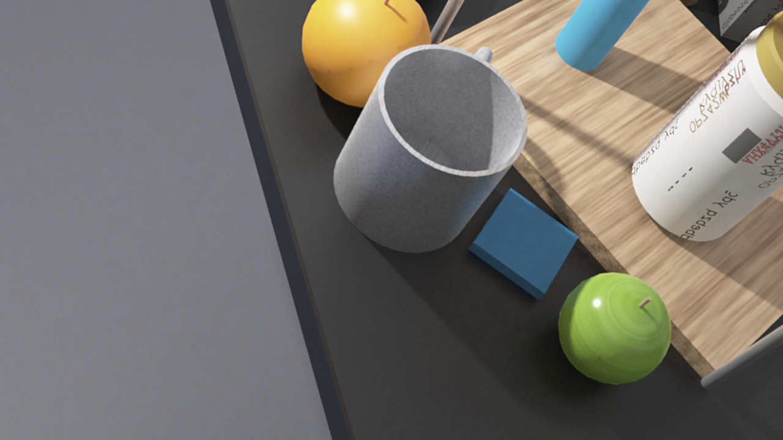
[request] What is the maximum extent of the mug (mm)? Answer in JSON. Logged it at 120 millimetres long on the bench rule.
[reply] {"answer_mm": 120}
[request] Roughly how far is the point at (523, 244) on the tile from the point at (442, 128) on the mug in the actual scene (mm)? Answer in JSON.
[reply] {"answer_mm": 86}
